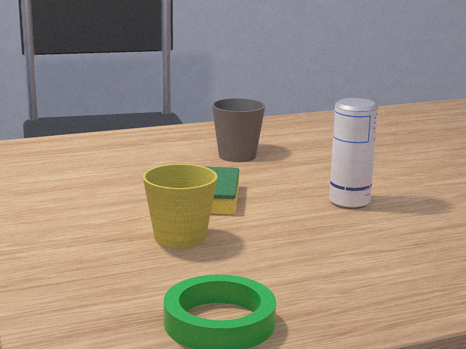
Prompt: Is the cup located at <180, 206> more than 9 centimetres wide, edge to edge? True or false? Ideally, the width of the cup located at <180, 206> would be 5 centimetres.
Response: false

